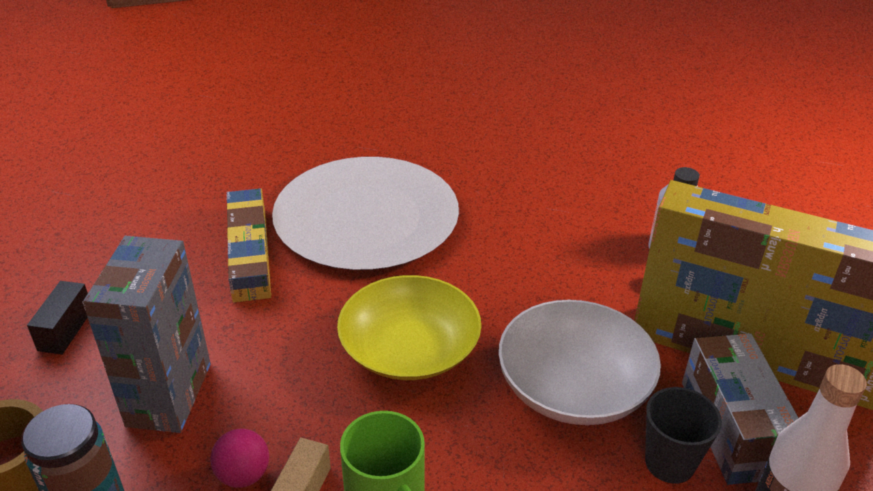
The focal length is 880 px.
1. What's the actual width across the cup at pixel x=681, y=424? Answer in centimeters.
7
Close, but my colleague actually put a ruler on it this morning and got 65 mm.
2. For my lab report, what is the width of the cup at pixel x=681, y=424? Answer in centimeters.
6.5
